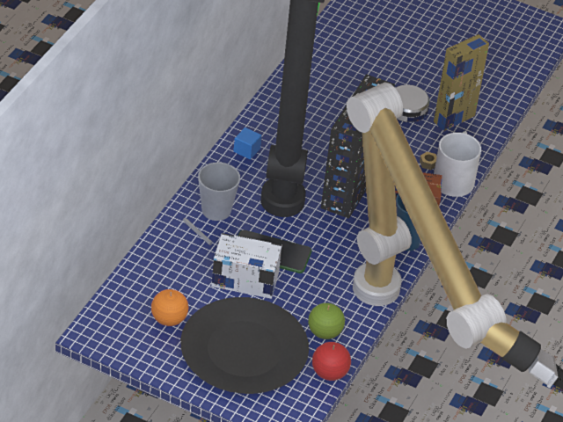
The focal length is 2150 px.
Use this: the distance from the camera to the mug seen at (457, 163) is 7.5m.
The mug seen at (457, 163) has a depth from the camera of 7.5m.
